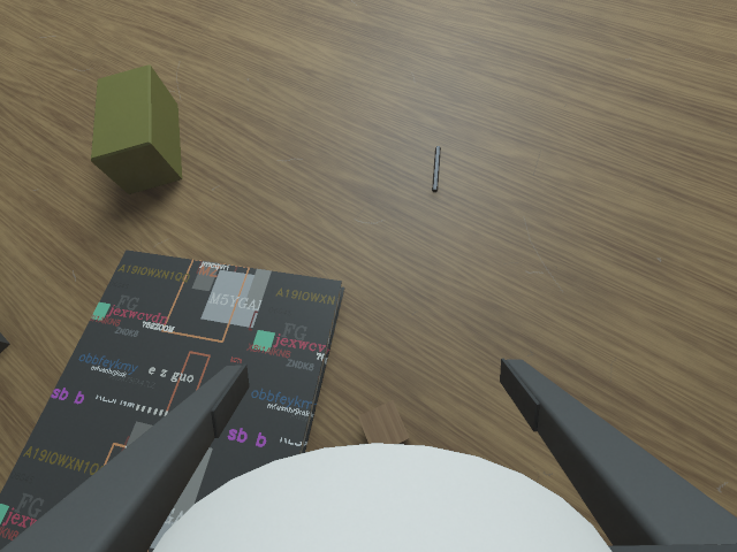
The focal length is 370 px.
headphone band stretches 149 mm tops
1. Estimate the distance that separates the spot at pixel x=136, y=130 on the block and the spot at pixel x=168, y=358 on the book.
158 mm
